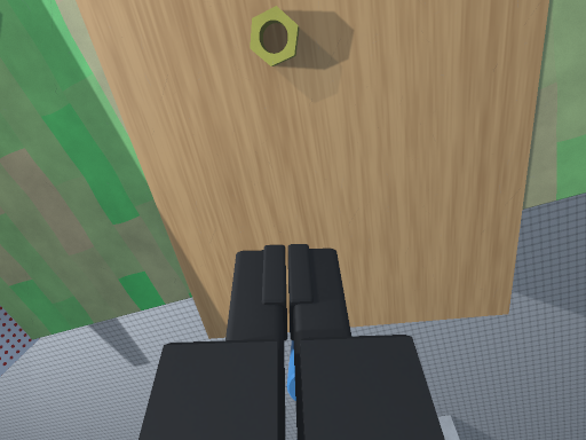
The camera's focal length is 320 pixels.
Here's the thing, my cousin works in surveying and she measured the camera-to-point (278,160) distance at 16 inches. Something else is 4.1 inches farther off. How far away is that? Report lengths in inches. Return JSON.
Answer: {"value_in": 20.1}
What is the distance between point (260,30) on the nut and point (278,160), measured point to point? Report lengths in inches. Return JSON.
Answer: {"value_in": 5.7}
